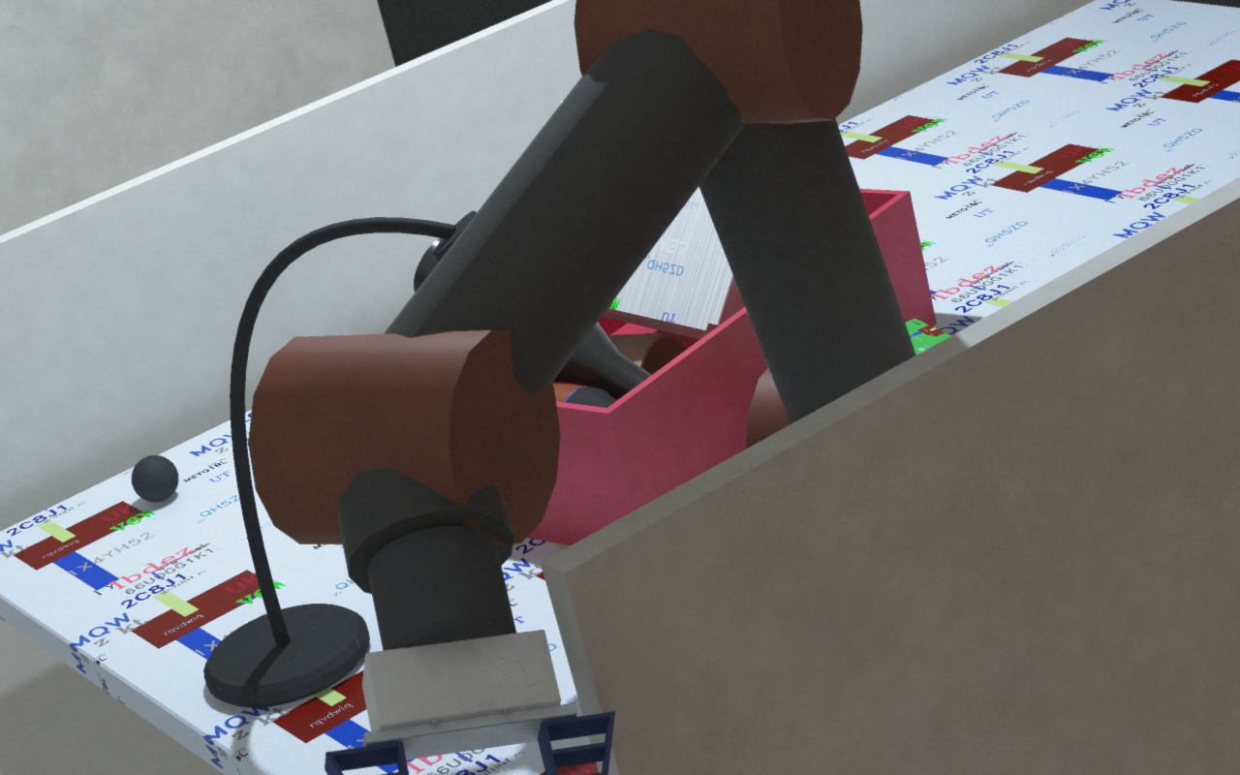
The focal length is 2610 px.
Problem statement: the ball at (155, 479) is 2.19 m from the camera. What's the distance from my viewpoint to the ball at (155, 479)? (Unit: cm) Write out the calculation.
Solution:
Distance = 219.0 cm (given)
So the depth is 219.0 cm.
